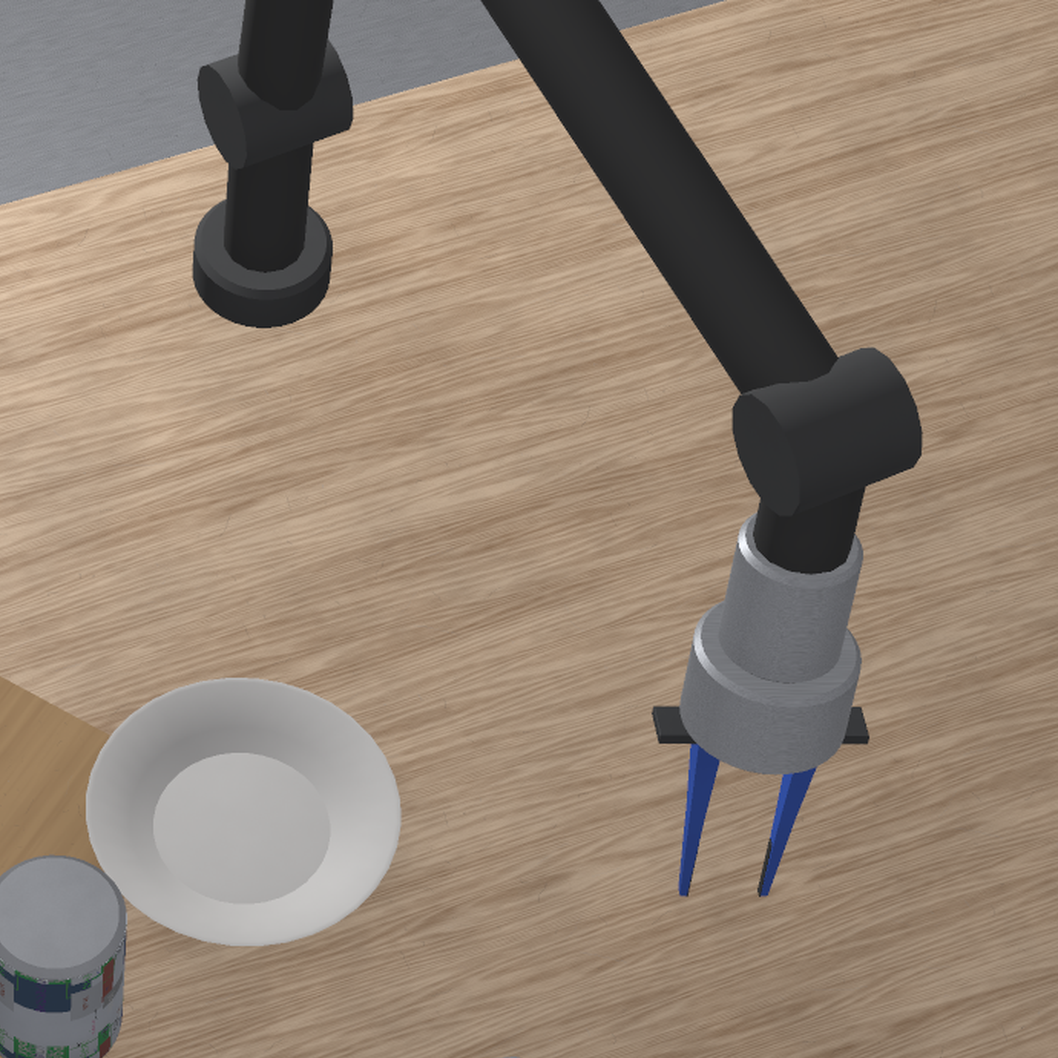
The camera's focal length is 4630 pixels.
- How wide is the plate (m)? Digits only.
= 0.17
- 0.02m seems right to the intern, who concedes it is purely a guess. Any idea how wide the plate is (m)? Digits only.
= 0.17
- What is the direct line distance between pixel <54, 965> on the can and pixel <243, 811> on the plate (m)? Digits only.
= 0.22
